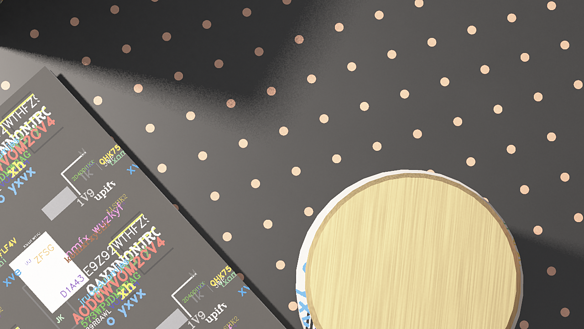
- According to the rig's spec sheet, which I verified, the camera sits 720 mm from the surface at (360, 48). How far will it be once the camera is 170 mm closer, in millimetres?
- It works out to 550 mm.
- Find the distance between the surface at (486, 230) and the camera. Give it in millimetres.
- The depth is 580 mm.
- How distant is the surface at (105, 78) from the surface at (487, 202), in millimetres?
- I get 214 mm.
